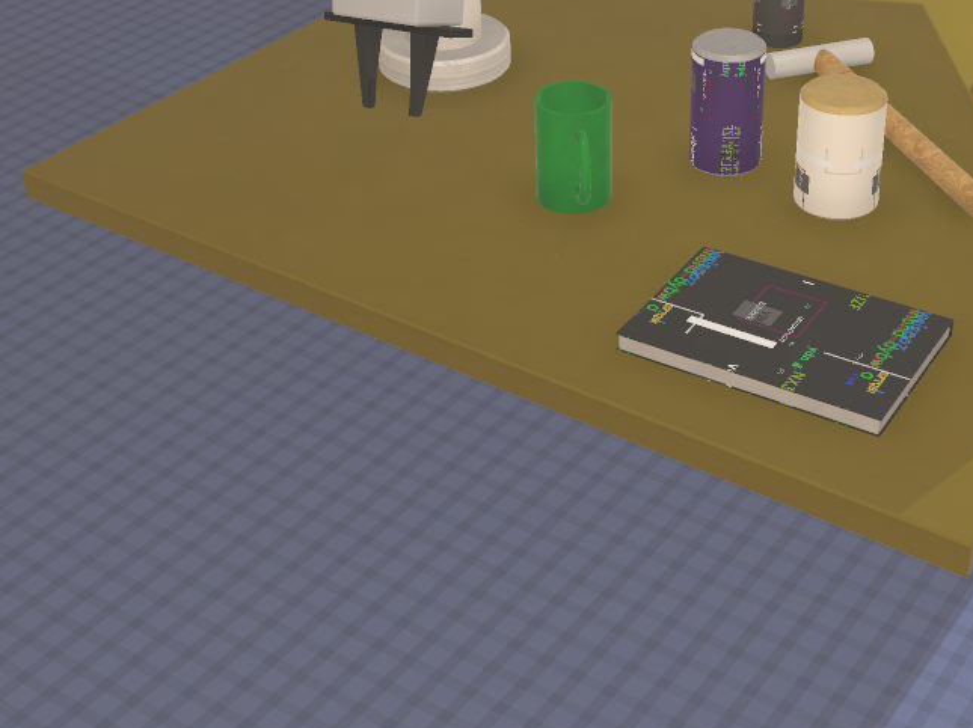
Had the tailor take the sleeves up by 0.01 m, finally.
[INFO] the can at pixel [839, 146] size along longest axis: 0.13 m
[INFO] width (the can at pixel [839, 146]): 0.07 m
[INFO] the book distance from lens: 1.3 m
